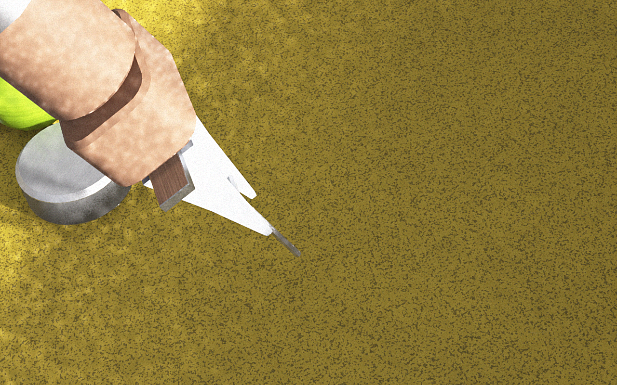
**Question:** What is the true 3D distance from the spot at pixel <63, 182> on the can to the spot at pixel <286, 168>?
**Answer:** 16.6cm

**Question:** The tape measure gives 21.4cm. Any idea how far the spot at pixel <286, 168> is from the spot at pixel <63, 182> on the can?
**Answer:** 21.4cm

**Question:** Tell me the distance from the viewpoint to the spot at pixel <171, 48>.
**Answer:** 125.8cm

